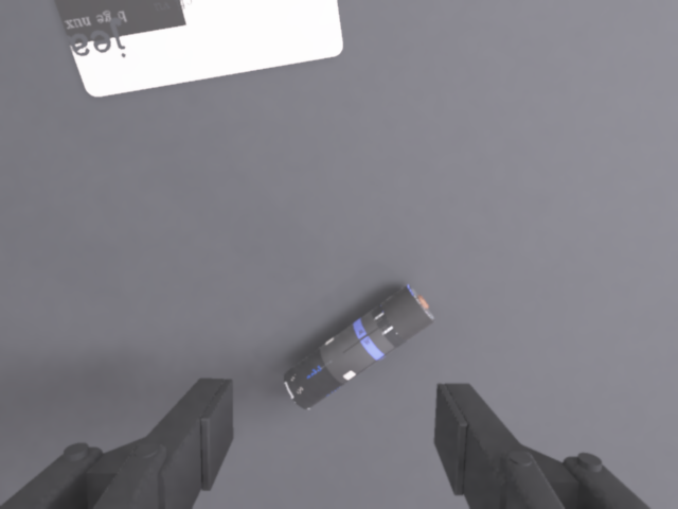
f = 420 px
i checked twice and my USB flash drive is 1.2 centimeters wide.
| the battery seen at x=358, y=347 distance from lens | 16.3 centimeters. |
